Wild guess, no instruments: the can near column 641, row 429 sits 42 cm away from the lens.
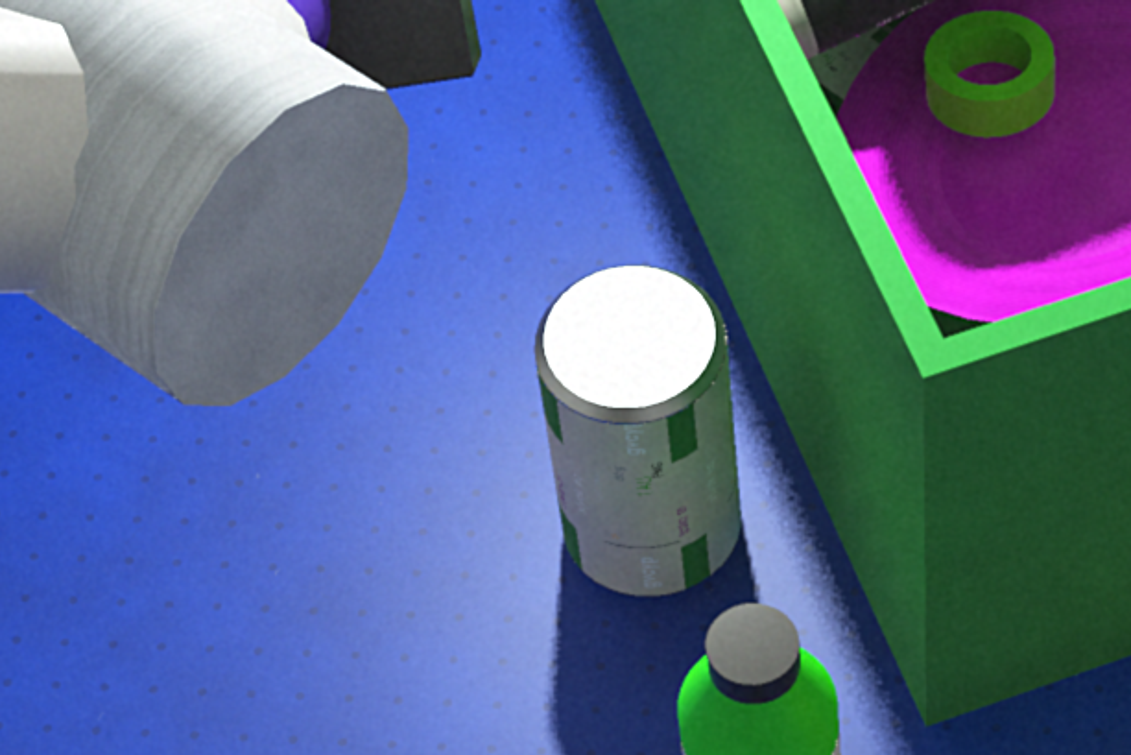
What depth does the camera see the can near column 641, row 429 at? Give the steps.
Actual span ≈ 6.4 cm
Edges: (549, 438), (733, 423)
Span in pixels = √((733 - 549)² + (438 - 423)²) = 185 px
Focal length ≈ 3800 px
Depth = focal length × actual span / span in pixels = 3800 × 6.4 / 185 = 131.5 cm
